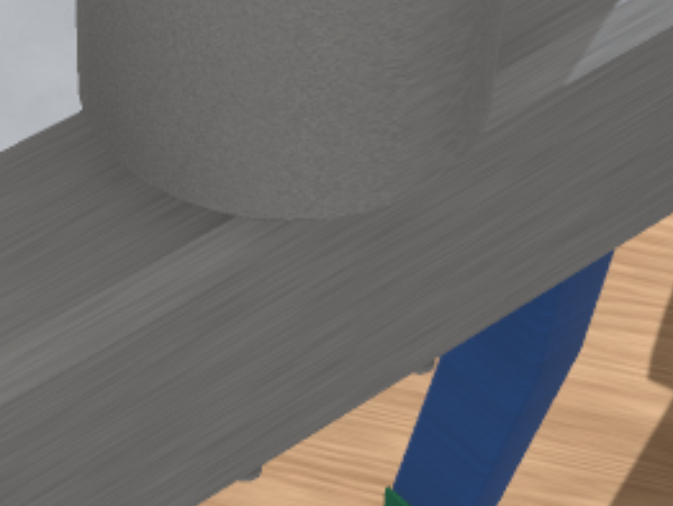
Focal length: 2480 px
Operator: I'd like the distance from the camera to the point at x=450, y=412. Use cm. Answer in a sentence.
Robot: The point at x=450, y=412 sits 42.6 cm from the camera.
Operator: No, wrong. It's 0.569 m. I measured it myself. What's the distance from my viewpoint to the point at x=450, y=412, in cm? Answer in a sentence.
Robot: The z-distance from the camera to the point at x=450, y=412 is 56.9 cm.
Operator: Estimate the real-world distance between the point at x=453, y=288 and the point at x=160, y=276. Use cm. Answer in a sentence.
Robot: The Euclidean distance from the point at x=453, y=288 to the point at x=160, y=276 measures 8.1 cm.
